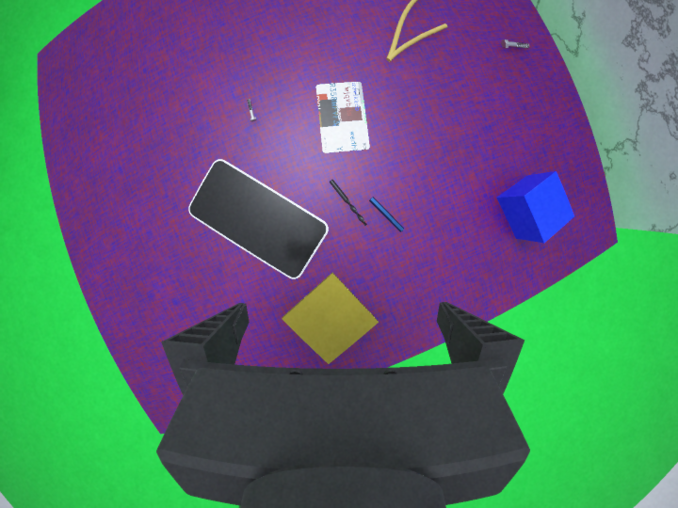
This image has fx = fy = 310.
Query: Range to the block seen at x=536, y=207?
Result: The block seen at x=536, y=207 sits about 30cm away.
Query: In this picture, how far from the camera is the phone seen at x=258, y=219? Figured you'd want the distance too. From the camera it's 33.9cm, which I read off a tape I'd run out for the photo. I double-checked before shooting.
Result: 33.9cm.
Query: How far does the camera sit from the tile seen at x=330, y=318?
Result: The camera is 35.9cm from the tile seen at x=330, y=318.
